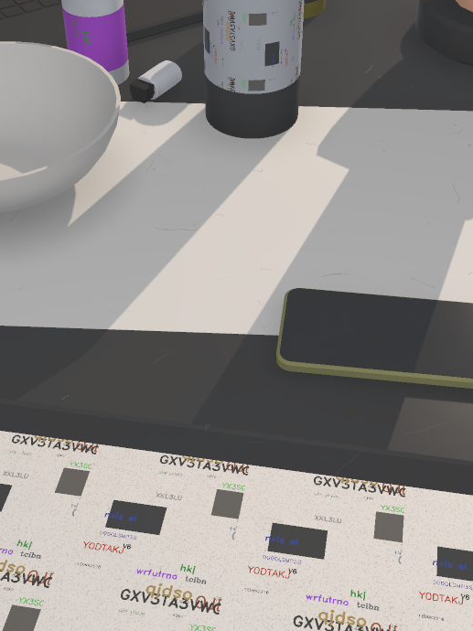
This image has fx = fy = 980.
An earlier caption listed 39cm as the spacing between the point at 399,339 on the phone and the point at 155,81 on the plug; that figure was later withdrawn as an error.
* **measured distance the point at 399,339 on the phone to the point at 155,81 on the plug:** 34cm.
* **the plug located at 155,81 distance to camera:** 81cm.
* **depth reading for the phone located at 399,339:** 60cm.
